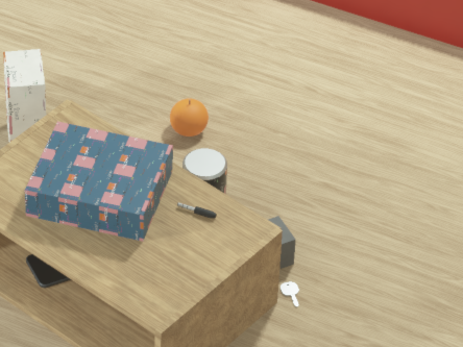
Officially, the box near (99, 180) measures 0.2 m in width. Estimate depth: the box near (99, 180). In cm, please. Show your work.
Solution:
True span ≈ 20.0 cm (given)
Edges: (36, 166), (162, 194)
Apparent span = sqrt((162 - 36)^2 + (194 - 166)^2) = 129 px
Focal length ≈ 2280 px
Depth = focal length * true span / apparent span = 2280 * 20.0 / 129 = 353.5 cm
